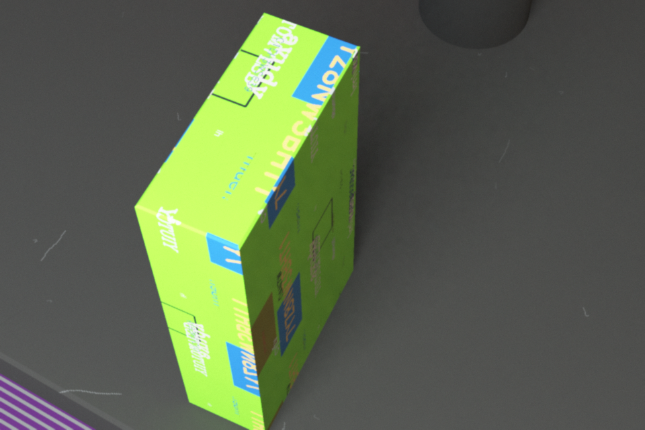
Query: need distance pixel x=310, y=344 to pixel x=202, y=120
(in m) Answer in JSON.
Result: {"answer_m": 0.156}
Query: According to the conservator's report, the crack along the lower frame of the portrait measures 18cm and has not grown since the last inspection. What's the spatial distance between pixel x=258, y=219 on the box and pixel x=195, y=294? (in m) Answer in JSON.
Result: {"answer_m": 0.051}
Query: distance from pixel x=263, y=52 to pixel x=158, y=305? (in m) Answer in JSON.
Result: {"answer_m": 0.169}
